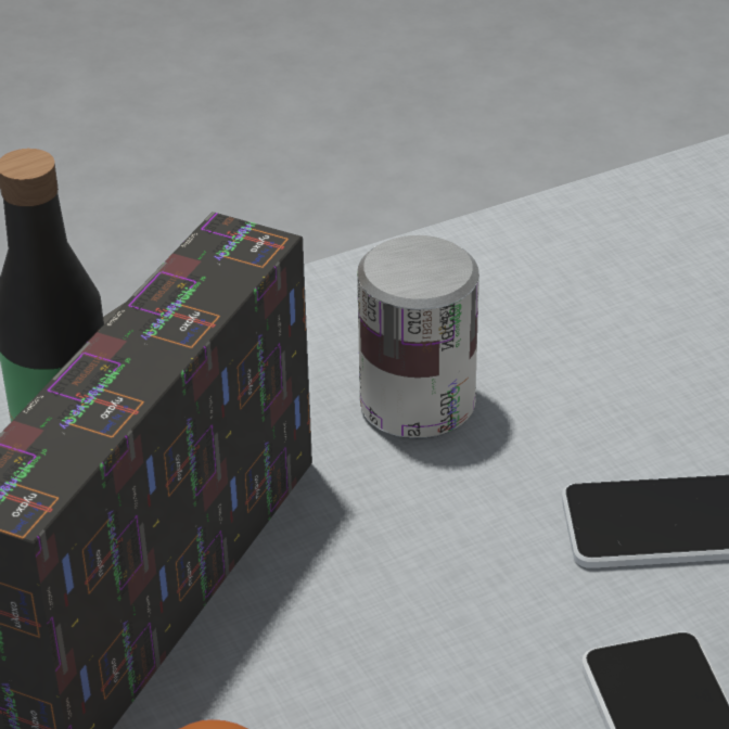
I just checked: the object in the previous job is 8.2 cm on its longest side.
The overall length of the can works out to 13 cm.
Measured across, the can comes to 7 cm.
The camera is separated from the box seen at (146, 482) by 101 cm.
